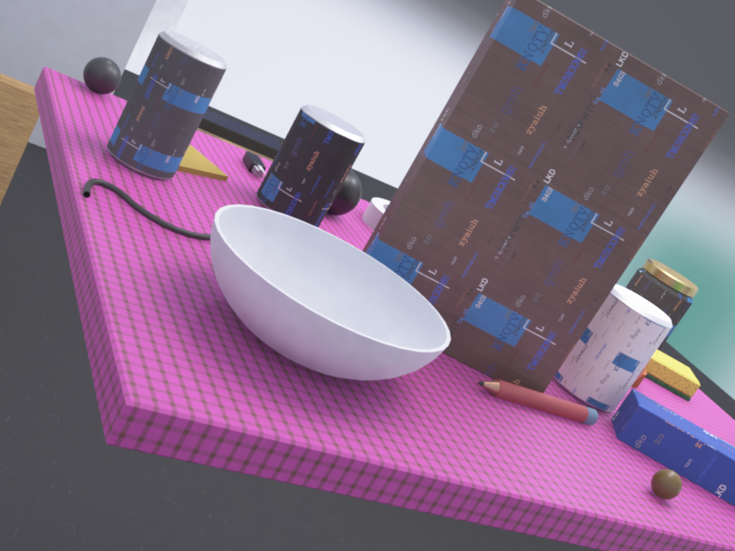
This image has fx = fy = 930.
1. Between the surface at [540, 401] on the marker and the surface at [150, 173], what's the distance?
approximately 40.2 centimeters
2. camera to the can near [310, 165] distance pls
approximately 92.3 centimeters
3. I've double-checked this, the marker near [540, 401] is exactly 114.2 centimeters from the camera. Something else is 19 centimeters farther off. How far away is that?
133.2 centimeters
